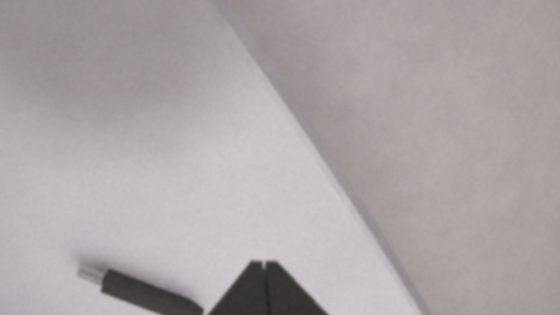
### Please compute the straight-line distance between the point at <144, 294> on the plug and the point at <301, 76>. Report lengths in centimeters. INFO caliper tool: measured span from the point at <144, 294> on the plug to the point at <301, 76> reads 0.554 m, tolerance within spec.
55.4 centimeters.

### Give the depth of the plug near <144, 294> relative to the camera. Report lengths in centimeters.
Approximately 13.8 centimeters.

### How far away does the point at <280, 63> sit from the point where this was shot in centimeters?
Approximately 65.8 centimeters.

